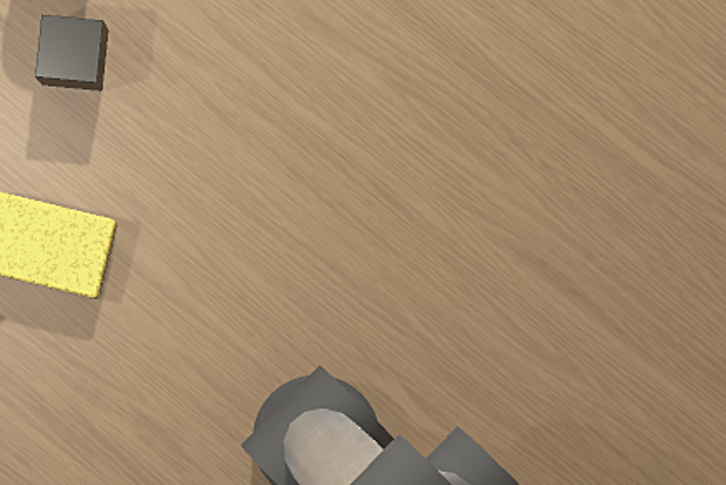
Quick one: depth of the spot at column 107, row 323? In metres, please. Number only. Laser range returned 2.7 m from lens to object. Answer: 2.7
